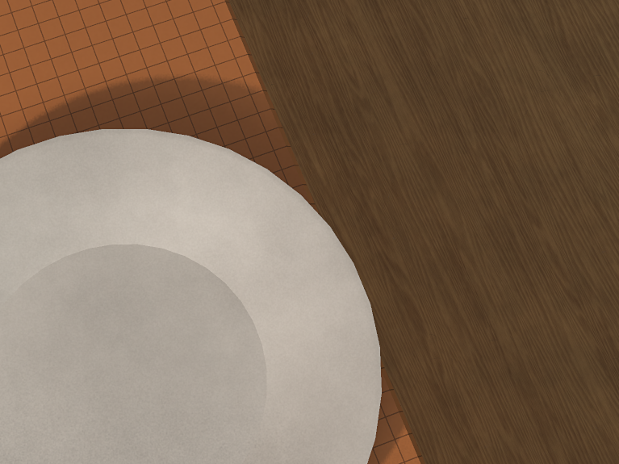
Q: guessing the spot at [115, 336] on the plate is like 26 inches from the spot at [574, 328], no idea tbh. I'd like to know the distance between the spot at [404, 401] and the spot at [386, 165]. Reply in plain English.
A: From the spot at [404, 401] to the spot at [386, 165] it is 9.1 inches.
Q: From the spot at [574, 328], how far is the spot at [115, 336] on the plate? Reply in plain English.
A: The Euclidean distance from the spot at [115, 336] on the plate to the spot at [574, 328] measures 29 inches.
